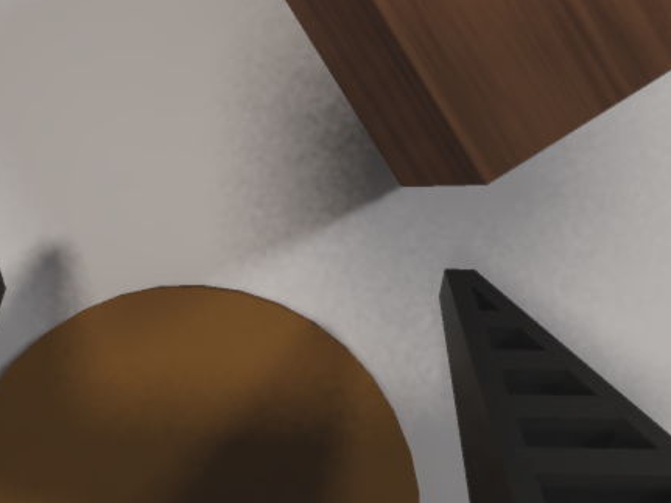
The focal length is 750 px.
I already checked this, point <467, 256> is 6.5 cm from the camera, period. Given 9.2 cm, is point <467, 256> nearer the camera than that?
yes

